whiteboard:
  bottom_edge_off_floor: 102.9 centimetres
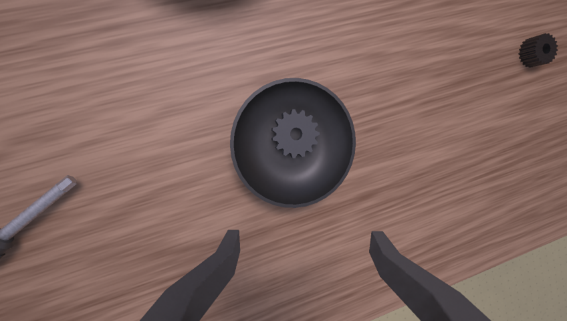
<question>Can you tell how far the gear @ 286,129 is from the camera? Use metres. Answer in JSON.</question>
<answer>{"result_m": 0.255}</answer>
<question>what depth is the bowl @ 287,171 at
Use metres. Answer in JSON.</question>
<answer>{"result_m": 0.267}</answer>
